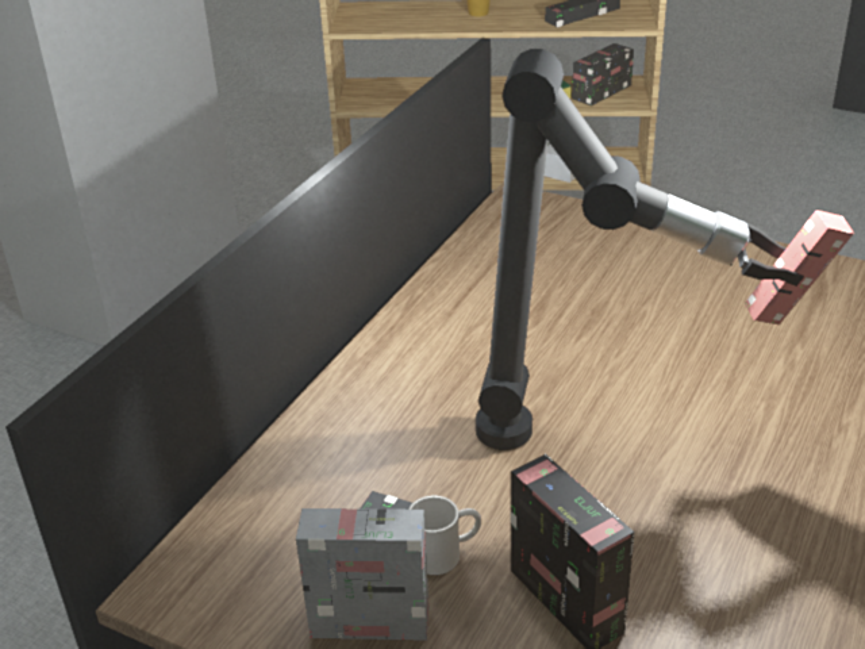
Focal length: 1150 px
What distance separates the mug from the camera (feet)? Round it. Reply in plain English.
The range from the camera to the mug is 5 ft.
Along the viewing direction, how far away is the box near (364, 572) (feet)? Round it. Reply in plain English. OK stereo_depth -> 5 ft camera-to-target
The distance between the lens and the box near (364, 572) is 5 ft.
